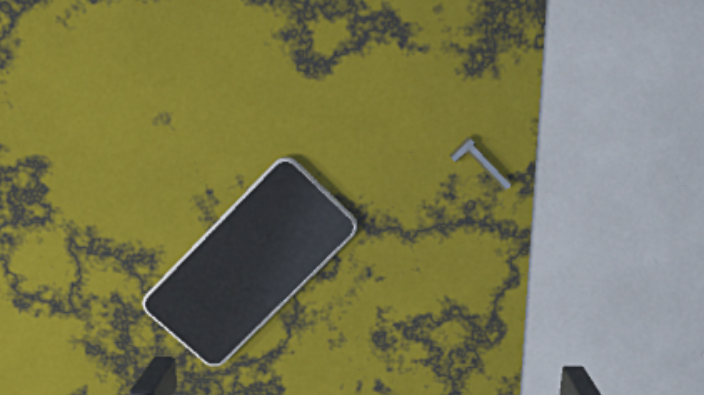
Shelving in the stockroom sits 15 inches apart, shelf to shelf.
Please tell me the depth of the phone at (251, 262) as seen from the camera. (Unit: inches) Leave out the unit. 17
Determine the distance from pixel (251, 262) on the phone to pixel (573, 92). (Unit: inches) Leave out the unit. 9.1
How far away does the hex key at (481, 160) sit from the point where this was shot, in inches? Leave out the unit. 16.5
